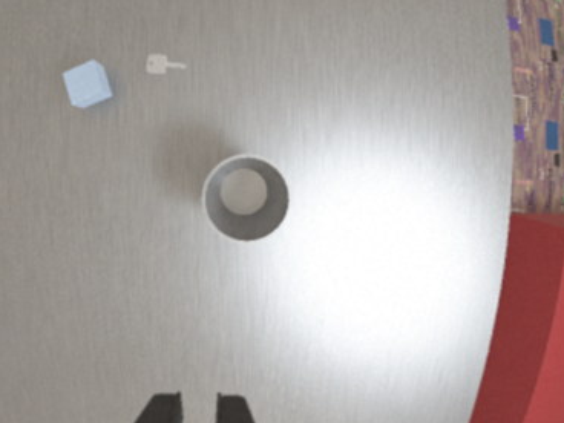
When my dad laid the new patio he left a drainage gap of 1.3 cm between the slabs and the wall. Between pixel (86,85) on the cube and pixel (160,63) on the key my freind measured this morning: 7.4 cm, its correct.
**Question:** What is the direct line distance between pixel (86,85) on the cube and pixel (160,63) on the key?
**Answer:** 7.4 cm

